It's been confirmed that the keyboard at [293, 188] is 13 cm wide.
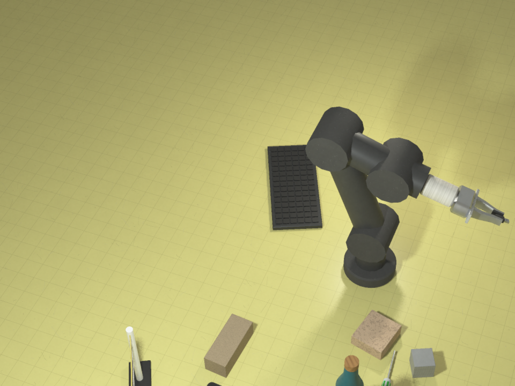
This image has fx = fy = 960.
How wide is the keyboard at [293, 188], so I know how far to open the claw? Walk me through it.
Real size = 13.0 cm (your figure)
There's nothing to calculate: the width is 13.0 cm.
